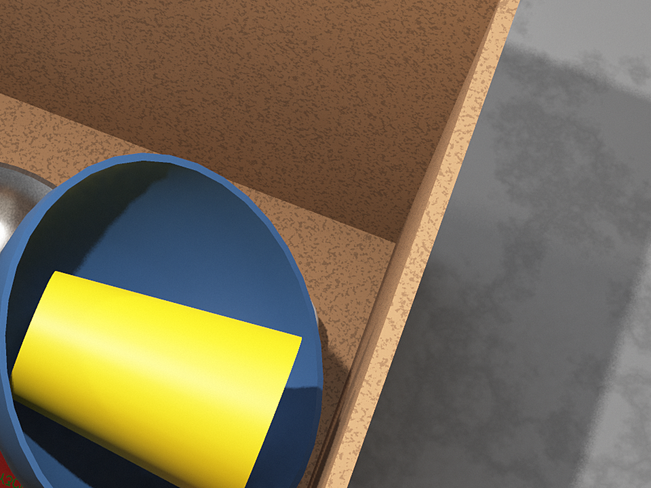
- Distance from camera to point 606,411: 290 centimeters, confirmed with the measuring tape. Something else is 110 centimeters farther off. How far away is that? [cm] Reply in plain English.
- That comes to 400 centimeters.
